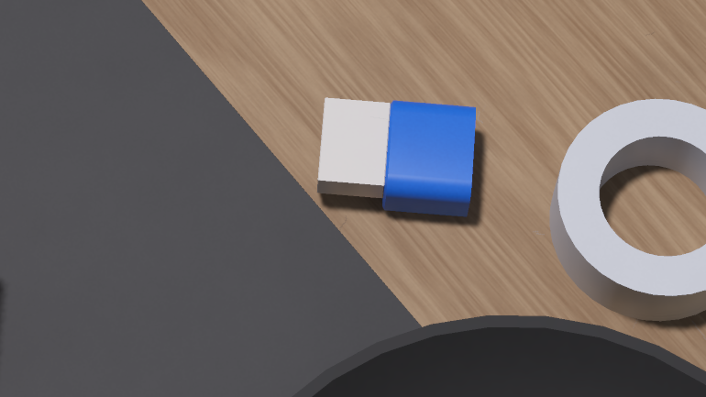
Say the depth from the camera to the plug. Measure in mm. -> Depth: 633 mm.
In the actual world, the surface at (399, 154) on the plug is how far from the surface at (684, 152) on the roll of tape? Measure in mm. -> Close to 72 mm.
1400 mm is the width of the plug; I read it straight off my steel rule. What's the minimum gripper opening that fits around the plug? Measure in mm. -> I think there's been a mix-up: it looks like 38 mm, not 1400 mm.
